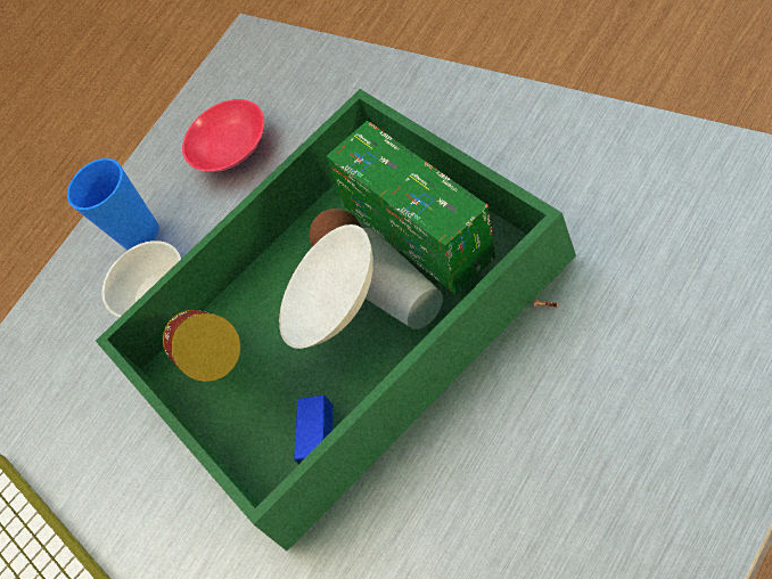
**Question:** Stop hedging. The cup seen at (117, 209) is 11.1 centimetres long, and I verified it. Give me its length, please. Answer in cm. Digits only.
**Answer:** 11.1

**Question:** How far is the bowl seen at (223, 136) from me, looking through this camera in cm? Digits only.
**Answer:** 129.3

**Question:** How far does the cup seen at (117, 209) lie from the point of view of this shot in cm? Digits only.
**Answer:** 117.6

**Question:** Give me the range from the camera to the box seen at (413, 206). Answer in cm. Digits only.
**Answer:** 95.9

